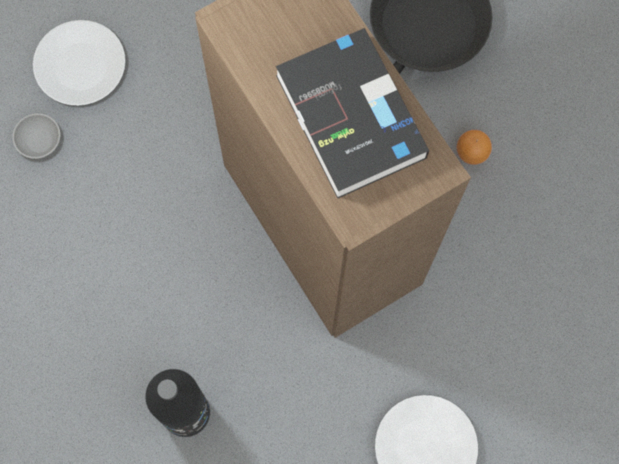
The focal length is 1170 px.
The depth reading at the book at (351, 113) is 1.56m.
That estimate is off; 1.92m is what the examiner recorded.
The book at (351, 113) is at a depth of 1.92m.
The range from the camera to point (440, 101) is 2.82m.
